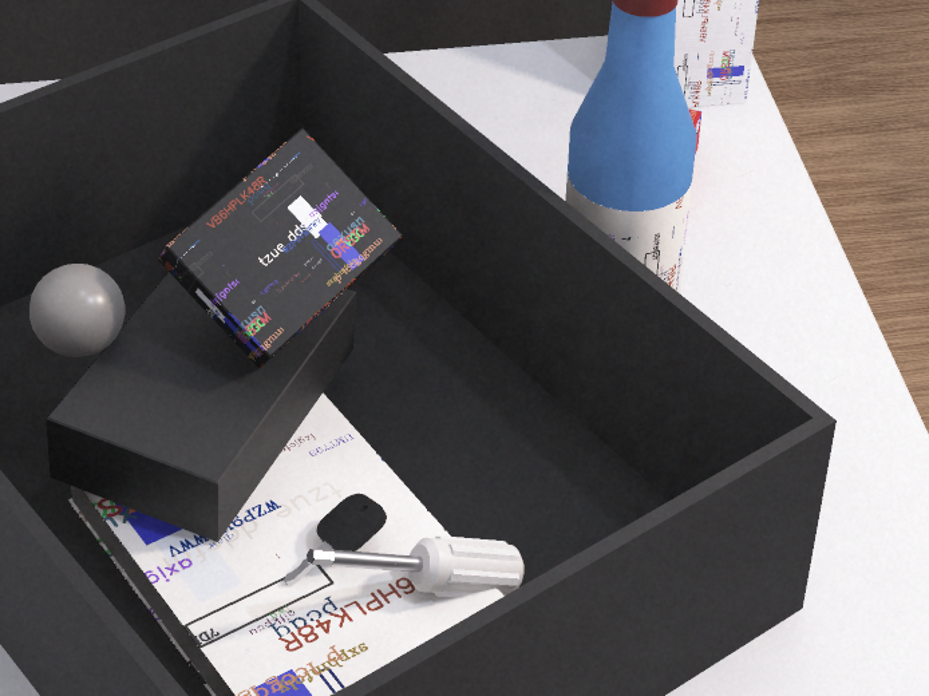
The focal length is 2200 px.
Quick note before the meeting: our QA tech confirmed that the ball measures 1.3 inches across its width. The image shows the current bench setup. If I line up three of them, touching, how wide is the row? That comes to 3.9 inches.
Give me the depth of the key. The camera is 30.5 inches from the key.
